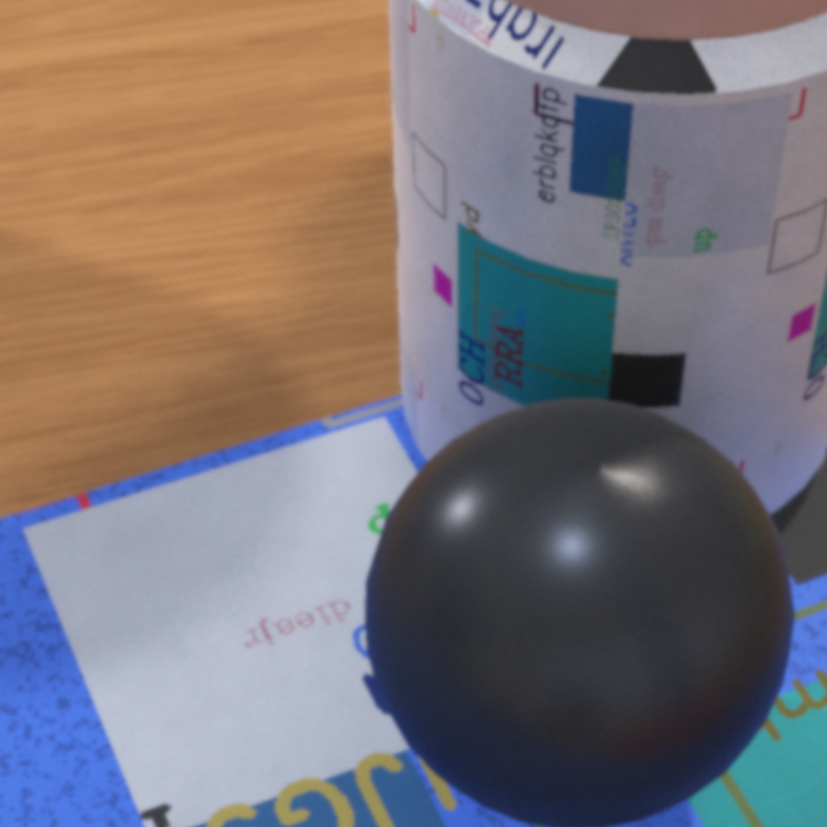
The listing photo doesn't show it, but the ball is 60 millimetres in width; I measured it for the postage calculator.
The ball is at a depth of 254 millimetres.
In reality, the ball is 60 millimetres wide.
